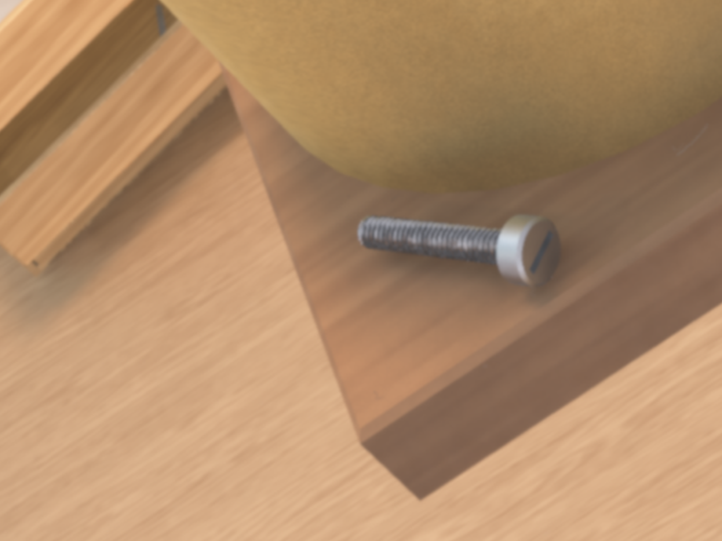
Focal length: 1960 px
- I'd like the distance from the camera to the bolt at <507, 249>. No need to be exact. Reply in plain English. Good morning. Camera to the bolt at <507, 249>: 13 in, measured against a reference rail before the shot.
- That's 13 in.
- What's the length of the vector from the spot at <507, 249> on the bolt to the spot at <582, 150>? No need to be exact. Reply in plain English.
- I get 1 in.
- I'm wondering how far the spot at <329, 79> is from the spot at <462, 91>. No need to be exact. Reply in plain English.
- I get 1 in.
